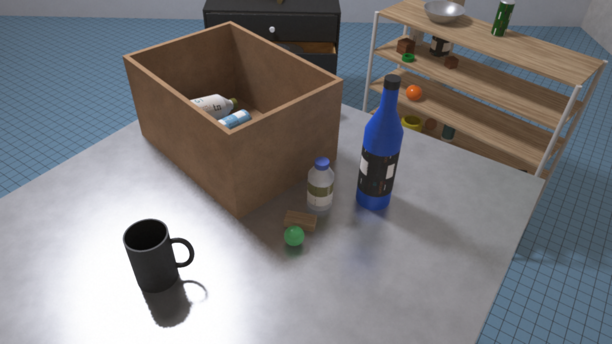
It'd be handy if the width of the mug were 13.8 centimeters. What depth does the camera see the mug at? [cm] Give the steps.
Real size ≈ 12.5 cm
Opposite edges: (124, 231), (178, 276)
Apparent size = sqrt((178 - 124)^2 + (276 - 231)^2) = 70 px
Focal length ≈ 460 px
Distance = focal length * real size / apparent size = 460 * 12.5 / 70 = 82.1 cm
